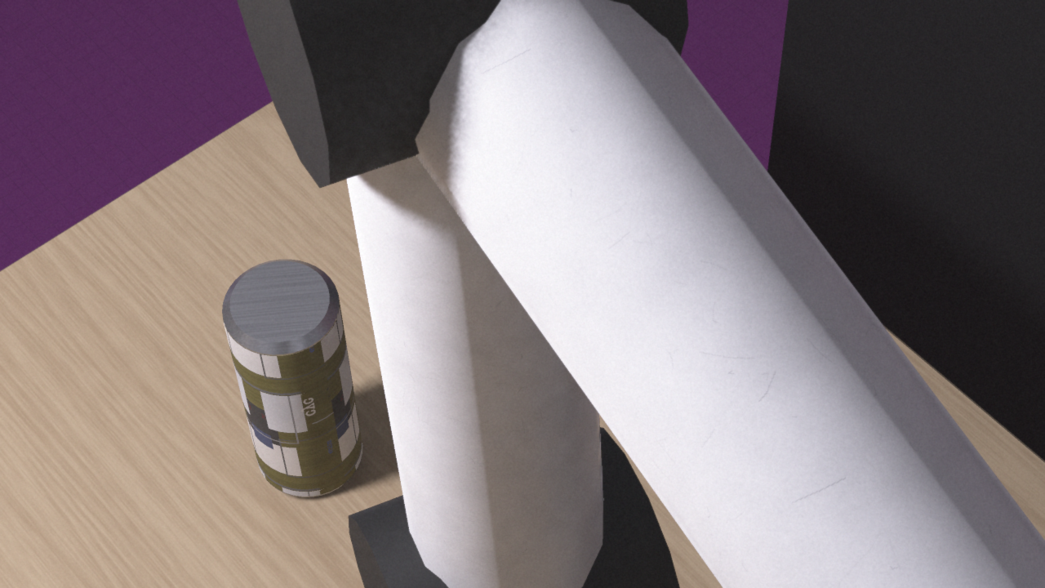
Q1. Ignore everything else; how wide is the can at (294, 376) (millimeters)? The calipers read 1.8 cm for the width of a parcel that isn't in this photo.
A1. 51 millimetres

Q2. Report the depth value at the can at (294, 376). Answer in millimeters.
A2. 915 millimetres

